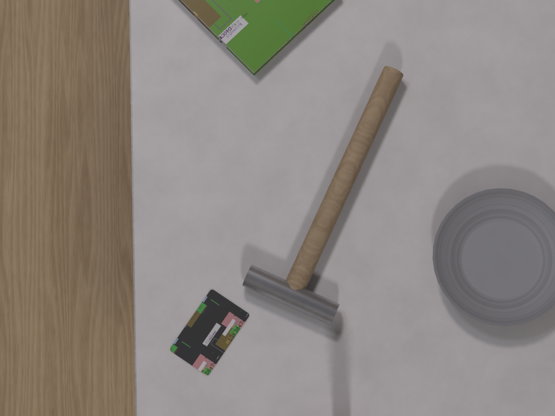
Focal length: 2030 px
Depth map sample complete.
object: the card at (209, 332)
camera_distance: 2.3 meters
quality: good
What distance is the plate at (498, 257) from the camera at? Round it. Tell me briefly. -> That's 2.3 meters.
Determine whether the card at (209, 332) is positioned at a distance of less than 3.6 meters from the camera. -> yep
